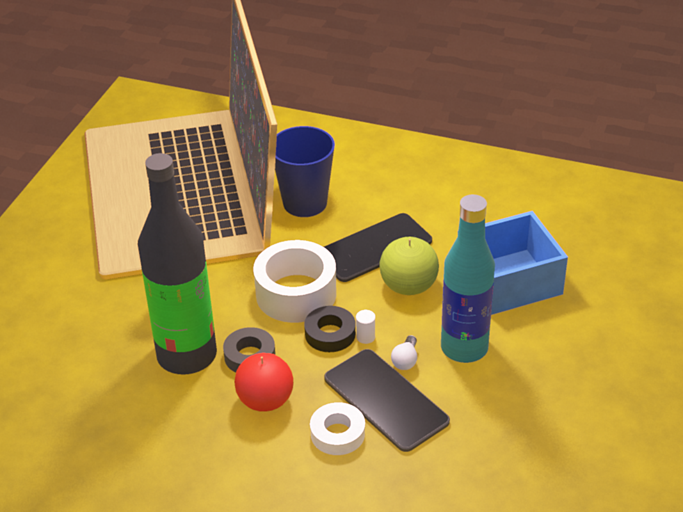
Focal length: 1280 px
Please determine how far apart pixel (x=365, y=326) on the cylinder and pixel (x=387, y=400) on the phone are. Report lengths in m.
0.11

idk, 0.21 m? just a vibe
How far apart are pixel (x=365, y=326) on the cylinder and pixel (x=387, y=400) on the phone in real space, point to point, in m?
0.11

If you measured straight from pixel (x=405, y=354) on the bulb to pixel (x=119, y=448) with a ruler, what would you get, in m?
0.36

